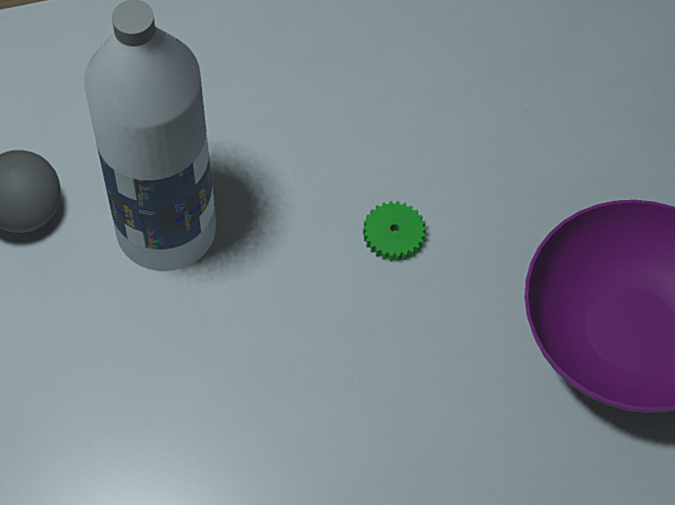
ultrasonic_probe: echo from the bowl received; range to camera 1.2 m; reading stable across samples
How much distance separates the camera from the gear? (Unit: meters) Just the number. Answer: 1.22
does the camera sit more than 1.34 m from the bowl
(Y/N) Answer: N
